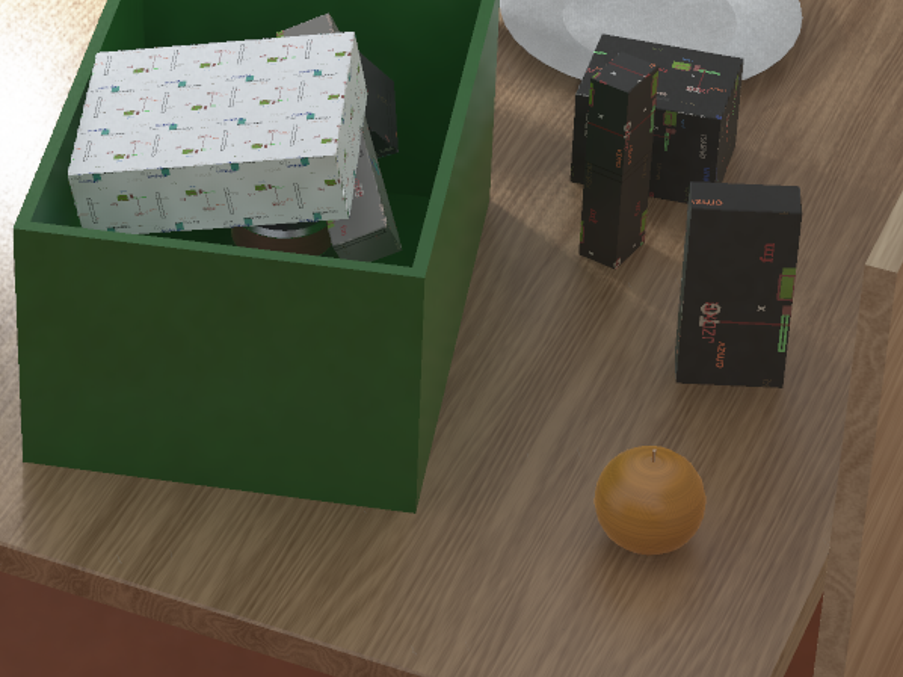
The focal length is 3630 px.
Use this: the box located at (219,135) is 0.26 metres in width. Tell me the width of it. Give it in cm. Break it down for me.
Actual size ≈ 26.0 cm, as given
Answer: 26.0 cm
